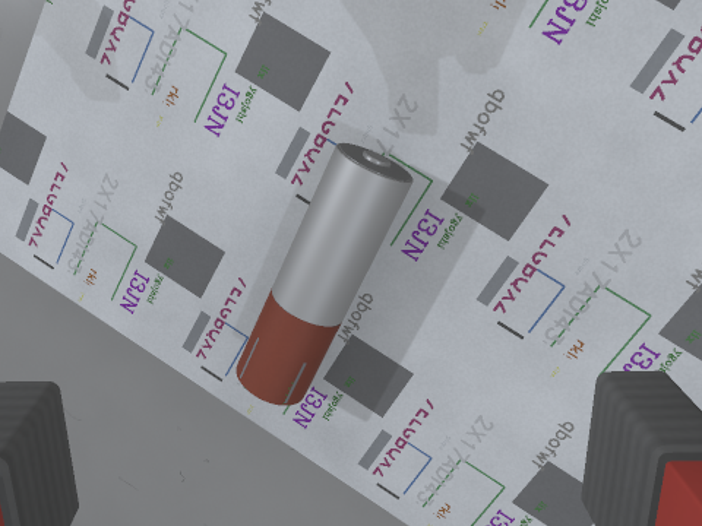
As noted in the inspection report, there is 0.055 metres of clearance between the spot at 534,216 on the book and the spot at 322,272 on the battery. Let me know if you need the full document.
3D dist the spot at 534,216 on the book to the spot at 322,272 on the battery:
0.055 metres.
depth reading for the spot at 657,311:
0.175 metres.
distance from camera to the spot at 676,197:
0.166 metres.
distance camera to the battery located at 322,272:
0.17 metres.
